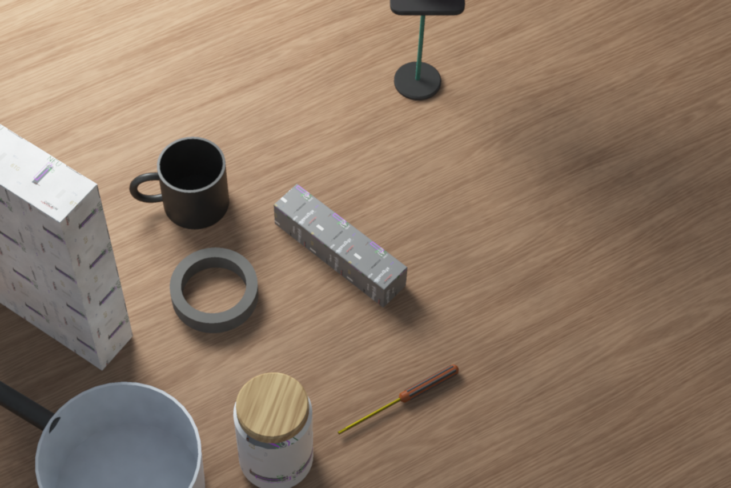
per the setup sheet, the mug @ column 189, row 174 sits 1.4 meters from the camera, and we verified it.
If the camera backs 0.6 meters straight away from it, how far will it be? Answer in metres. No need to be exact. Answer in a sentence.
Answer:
That comes to 2 meters.
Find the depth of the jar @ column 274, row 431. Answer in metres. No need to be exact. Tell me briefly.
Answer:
1.1 meters from the camera.
